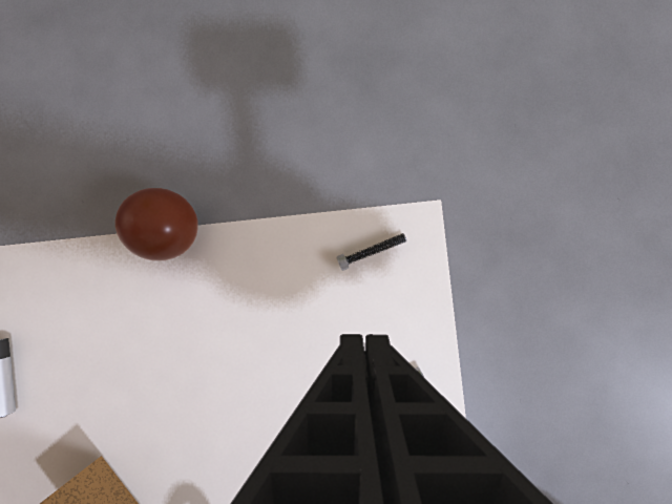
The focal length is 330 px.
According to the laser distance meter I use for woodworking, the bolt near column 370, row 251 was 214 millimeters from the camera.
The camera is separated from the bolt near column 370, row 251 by 214 millimeters.
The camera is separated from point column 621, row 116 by 220 millimeters.
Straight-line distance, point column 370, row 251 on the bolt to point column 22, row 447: 270 millimeters.
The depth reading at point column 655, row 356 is 213 millimeters.
